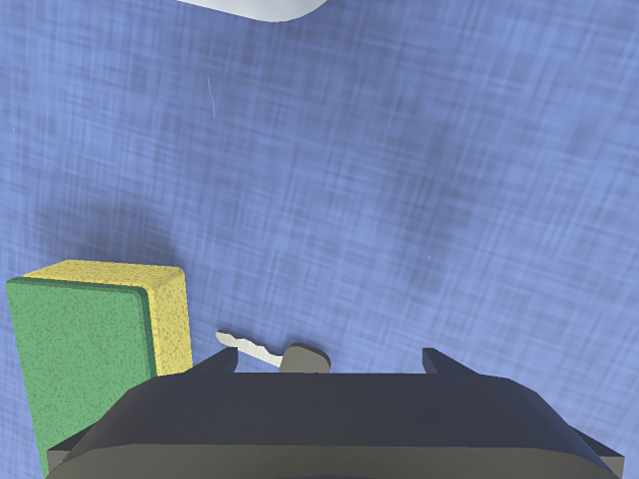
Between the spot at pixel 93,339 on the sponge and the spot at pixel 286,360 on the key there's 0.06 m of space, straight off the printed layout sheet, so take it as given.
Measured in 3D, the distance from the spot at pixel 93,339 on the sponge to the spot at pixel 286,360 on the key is 0.06 m.
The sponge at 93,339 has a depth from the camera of 0.12 m.
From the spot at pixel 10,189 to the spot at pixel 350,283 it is 0.13 m.
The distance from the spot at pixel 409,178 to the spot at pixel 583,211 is 0.05 m.
